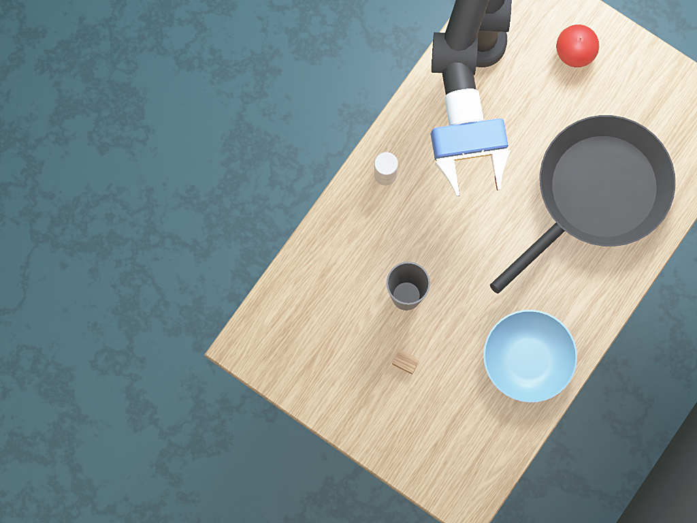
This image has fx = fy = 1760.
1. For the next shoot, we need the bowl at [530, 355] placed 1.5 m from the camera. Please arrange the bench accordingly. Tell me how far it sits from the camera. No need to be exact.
3.1 m
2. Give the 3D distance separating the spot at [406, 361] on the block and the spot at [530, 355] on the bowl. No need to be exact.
0.2 m
